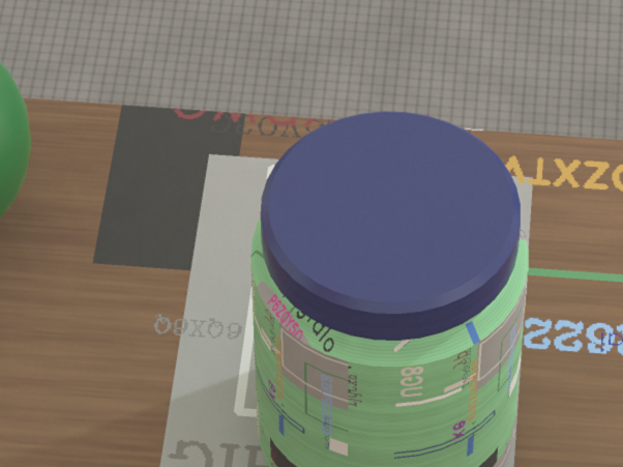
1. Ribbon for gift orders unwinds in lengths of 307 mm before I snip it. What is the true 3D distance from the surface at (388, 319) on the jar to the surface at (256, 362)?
Approximately 69 mm.
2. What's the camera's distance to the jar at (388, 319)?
The jar at (388, 319) sits about 696 mm away.
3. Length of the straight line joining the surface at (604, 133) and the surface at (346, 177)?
1396 mm or so.
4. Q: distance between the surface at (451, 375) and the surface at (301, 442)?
Roughly 53 mm.
